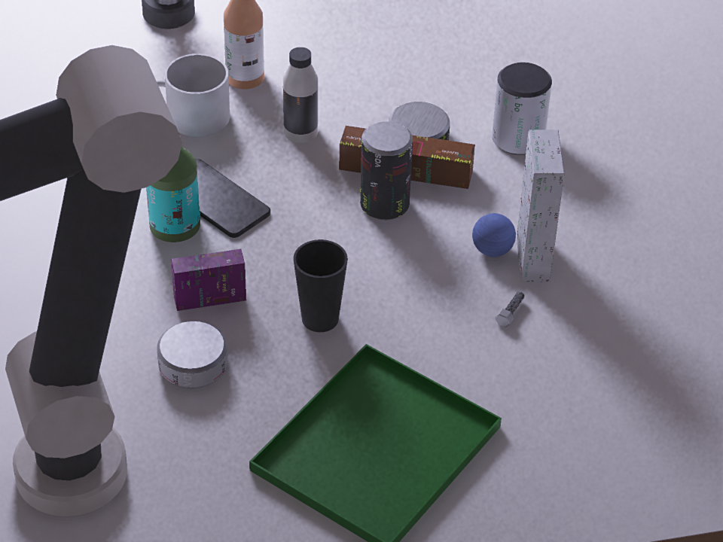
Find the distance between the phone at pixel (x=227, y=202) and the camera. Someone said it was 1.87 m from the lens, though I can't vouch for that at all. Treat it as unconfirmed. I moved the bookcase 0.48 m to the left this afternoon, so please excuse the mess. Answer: 2.38 m
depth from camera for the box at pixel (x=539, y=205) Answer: 2.2 m
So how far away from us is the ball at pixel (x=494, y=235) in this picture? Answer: 2.29 m
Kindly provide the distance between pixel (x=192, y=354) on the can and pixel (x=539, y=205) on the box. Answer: 0.46 m
